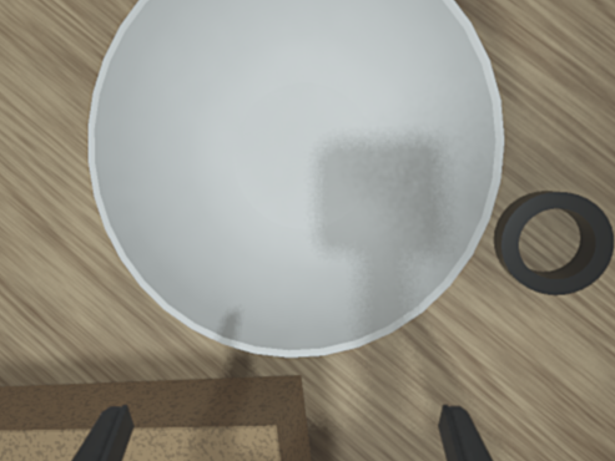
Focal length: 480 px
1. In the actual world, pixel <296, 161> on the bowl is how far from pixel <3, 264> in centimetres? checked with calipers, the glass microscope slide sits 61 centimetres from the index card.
19.2 cm
